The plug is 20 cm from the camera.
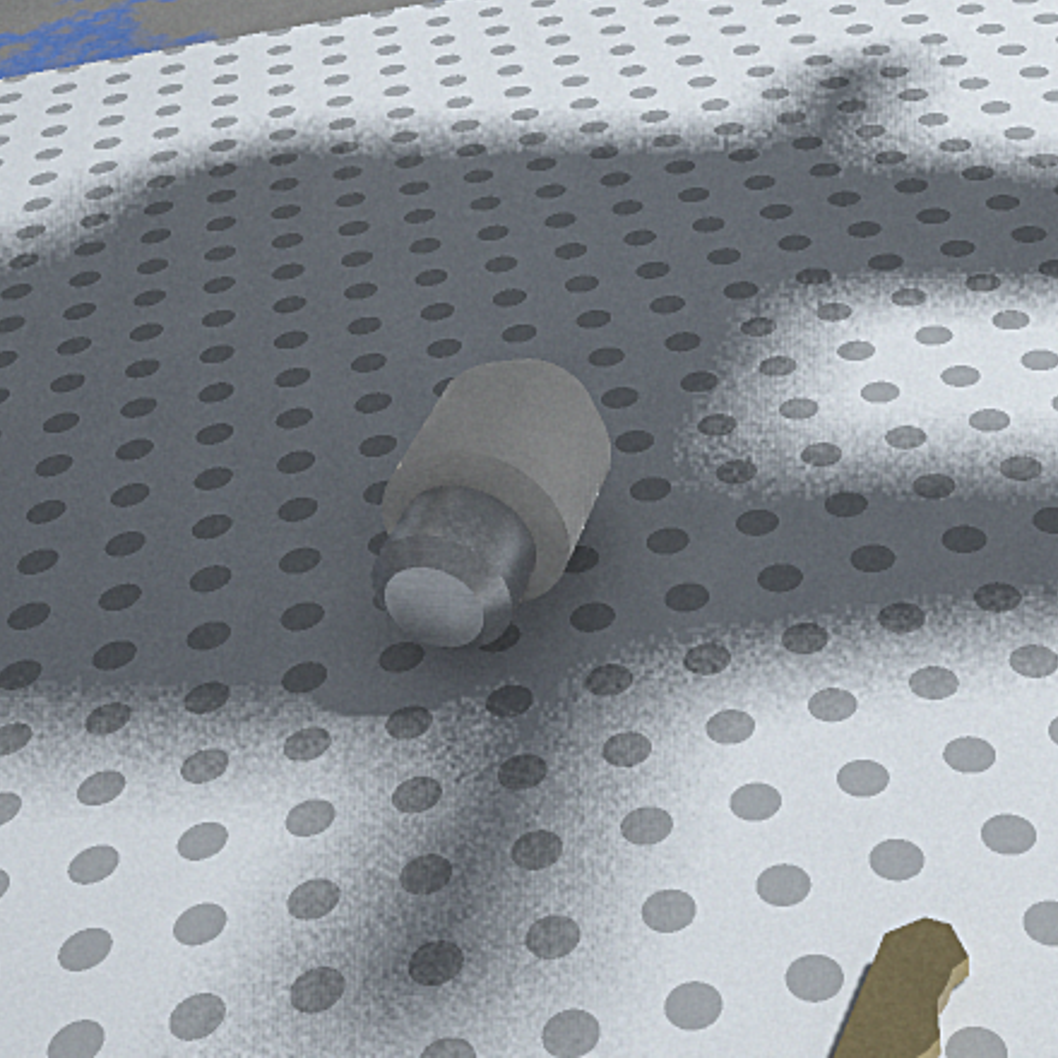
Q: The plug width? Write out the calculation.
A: Depth ≈ 20.0 cm, as given
Opposite edges: (408, 454), (570, 552)
Apparent size = √((570 - 408)² + (552 - 454)²) = 189 px
Focal length ≈ 1730 px
True size = depth · apparent size / focal length = 20.0 · 189 / 1730 = 2.2 cm
